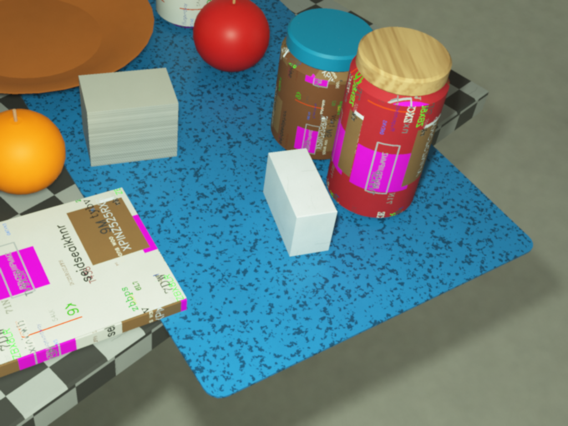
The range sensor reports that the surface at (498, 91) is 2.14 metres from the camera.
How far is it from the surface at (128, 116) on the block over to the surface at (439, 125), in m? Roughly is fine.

0.29

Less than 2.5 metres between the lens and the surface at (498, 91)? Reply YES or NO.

YES

